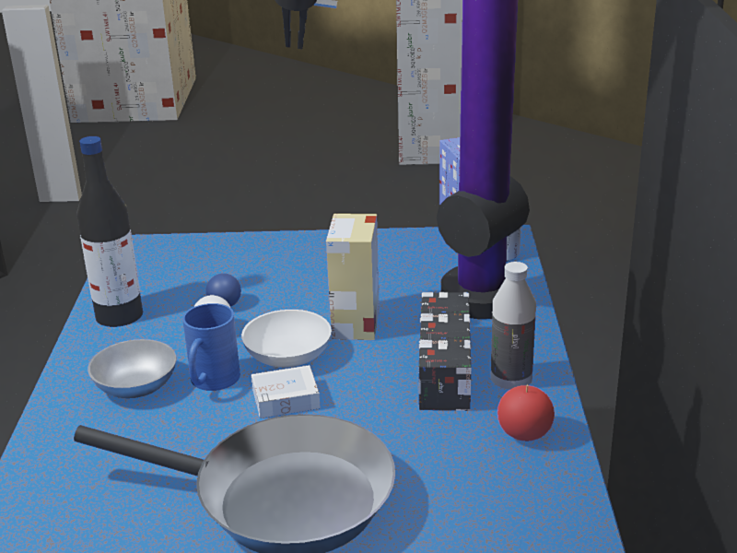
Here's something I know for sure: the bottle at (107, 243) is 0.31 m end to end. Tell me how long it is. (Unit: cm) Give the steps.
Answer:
Actual size: about 31.0 cm (given)
So the length is 31.0 cm.
